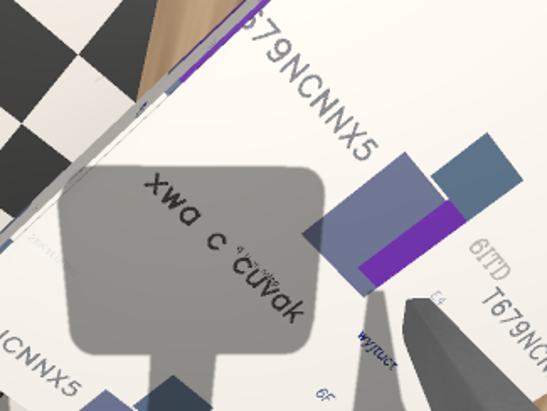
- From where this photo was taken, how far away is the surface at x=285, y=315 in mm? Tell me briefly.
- Measured from the camera, the surface at x=285, y=315 is 135 millimetres away.
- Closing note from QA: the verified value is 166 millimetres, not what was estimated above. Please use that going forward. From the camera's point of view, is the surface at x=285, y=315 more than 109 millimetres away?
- Yes
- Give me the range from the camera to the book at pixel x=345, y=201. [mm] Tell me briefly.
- The distance from the camera to the book at pixel x=345, y=201 is 153 millimetres.
